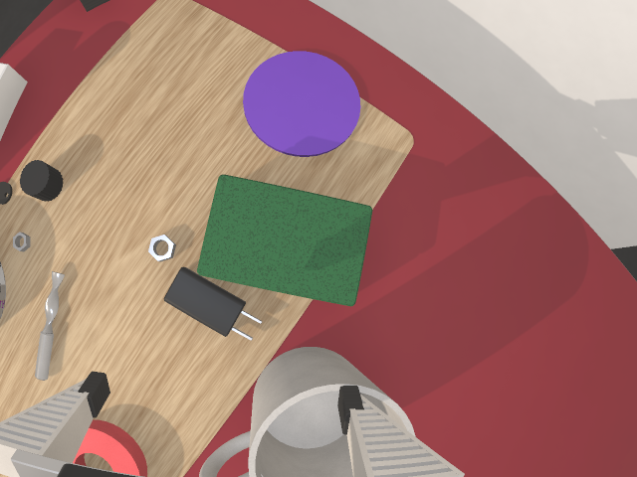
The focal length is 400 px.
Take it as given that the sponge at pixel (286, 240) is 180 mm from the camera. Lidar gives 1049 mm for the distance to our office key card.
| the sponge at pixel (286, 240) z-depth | 180 mm. |
